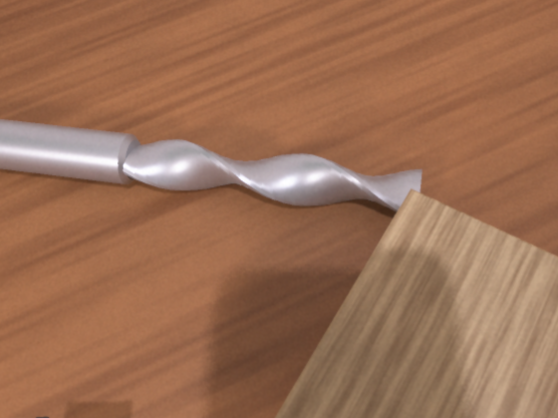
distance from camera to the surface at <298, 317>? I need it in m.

0.135m

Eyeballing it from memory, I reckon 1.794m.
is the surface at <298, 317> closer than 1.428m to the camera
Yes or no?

yes

